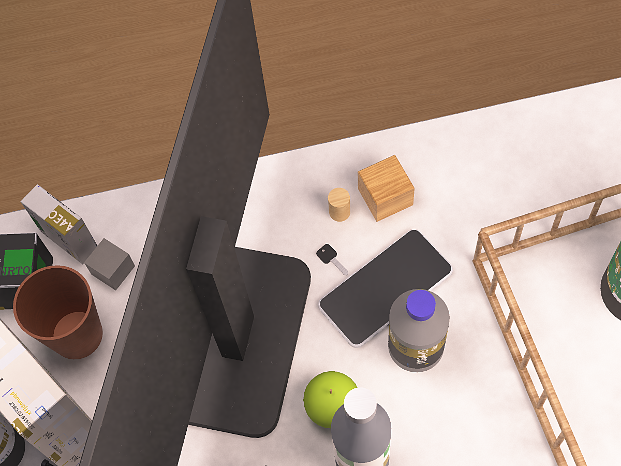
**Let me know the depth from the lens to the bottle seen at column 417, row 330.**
116.4 centimetres

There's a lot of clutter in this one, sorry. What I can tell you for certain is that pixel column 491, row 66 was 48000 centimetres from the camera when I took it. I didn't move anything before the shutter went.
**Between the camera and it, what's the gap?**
That 48000 centimetres doesn't fit this picture. I'd estimate 246.3 centimetres.

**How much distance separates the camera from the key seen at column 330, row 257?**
132.3 centimetres

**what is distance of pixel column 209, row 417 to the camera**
124.5 centimetres

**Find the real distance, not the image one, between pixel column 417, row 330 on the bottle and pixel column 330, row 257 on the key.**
19.6 centimetres

